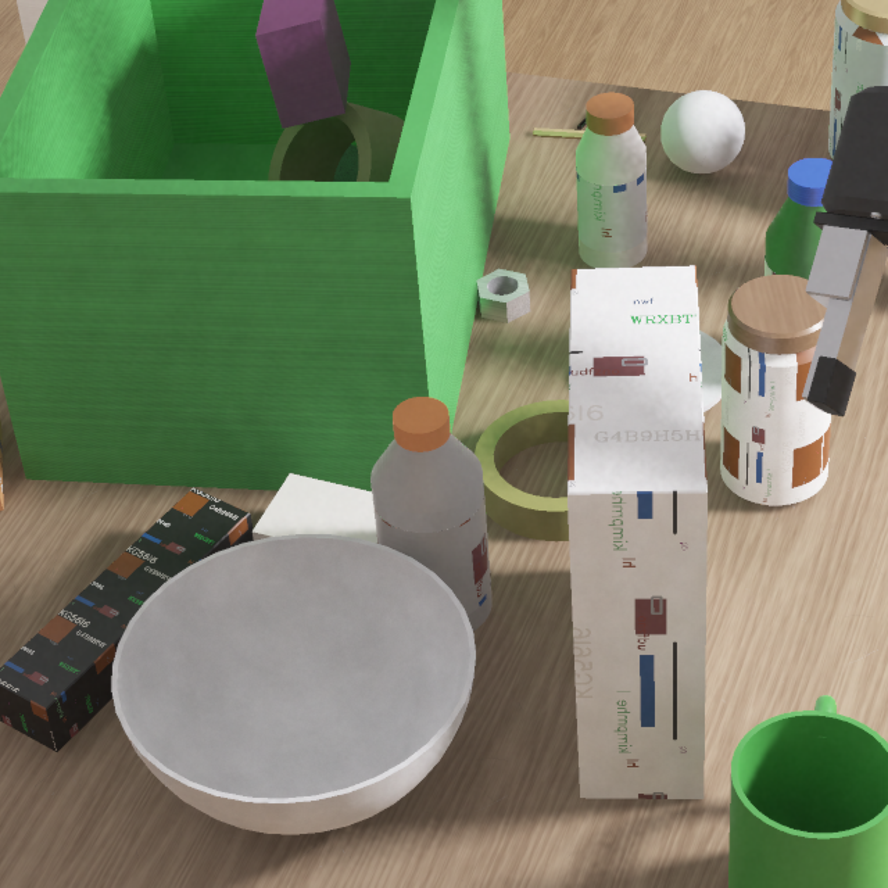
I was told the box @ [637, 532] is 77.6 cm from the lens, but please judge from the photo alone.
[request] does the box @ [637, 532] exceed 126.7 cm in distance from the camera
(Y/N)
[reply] N
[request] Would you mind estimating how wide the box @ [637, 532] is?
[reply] 6.2 cm
